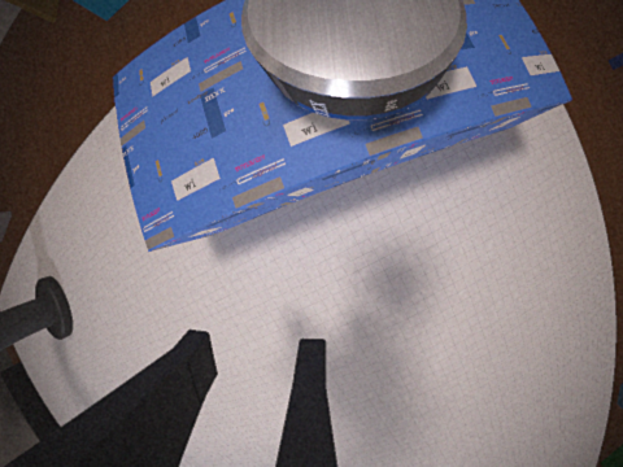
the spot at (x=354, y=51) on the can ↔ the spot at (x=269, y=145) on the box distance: 5.7 centimeters
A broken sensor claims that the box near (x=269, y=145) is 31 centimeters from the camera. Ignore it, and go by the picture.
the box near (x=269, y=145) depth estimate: 11.6 centimeters
